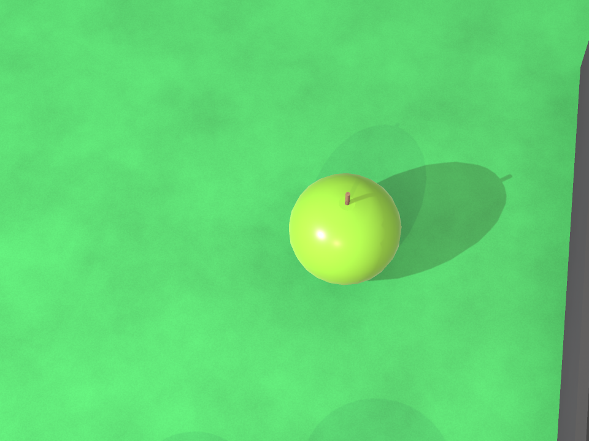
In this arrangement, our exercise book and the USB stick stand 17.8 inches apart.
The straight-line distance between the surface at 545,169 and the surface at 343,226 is 6 inches.
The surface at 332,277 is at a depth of 31.9 inches.
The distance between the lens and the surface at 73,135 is 34.9 inches.
